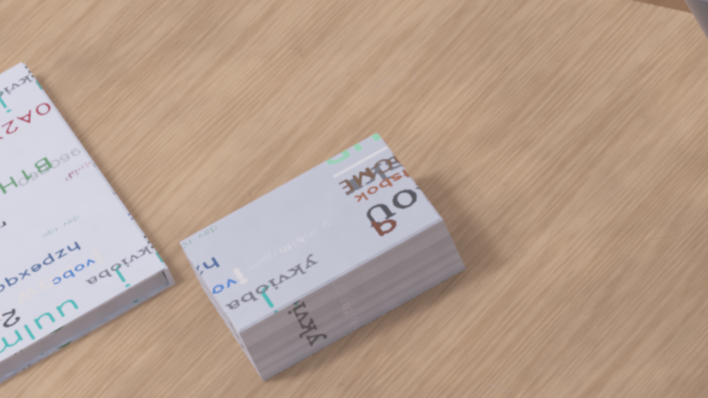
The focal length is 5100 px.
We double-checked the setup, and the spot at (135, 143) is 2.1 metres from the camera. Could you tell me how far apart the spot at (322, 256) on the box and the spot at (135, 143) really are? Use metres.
The distance from the spot at (322, 256) on the box to the spot at (135, 143) is 0.2 metres.

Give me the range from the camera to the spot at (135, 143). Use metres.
The depth of the spot at (135, 143) is 2.1 metres.

